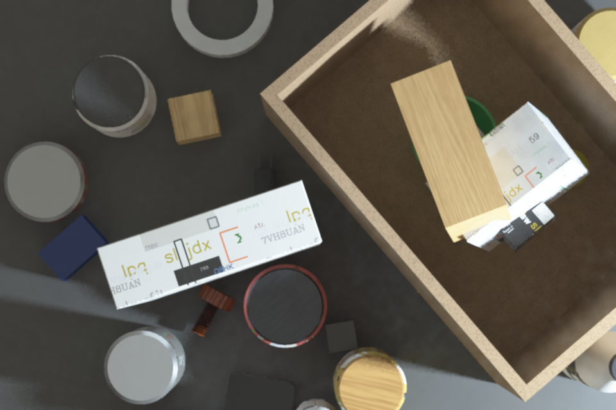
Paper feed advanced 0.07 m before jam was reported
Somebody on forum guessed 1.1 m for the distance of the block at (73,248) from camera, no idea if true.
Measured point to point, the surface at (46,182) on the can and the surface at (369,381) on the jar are 0.4 m apart.
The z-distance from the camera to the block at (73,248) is 1.67 m.
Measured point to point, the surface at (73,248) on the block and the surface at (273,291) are 0.23 m apart.
